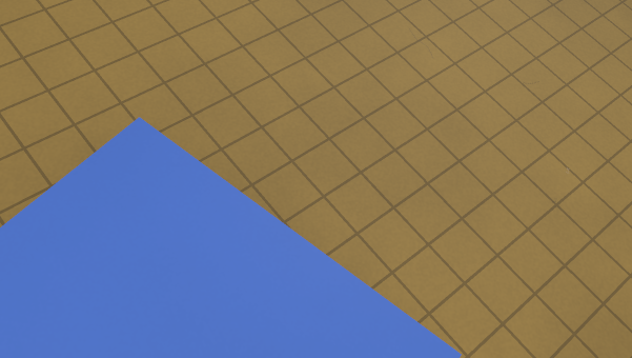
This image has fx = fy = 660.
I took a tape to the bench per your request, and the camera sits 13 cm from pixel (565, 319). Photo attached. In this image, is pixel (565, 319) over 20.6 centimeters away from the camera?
No

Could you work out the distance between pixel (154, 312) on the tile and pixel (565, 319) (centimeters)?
7.9 centimeters

